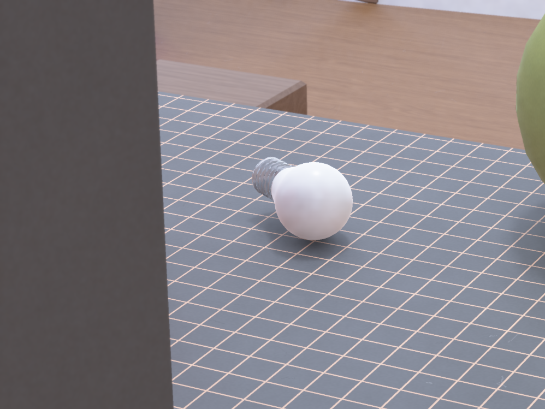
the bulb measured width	2.1 centimeters.
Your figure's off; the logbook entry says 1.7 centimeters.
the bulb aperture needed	1.7 centimeters.
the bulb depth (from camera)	43.7 centimeters.
